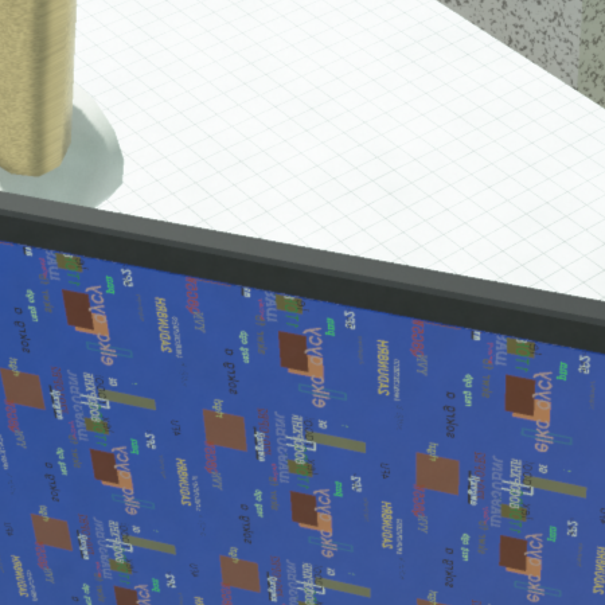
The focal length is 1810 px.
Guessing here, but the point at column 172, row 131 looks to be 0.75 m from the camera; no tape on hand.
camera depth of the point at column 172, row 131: 1.136 m
